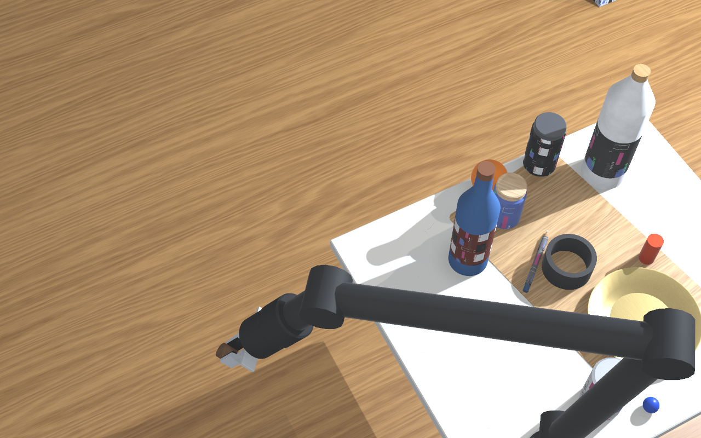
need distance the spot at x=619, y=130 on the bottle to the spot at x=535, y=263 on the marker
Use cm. 29 centimetres.
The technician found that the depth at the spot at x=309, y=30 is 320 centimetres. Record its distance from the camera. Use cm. 320 centimetres.
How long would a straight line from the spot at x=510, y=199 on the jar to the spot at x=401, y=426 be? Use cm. 89 centimetres.
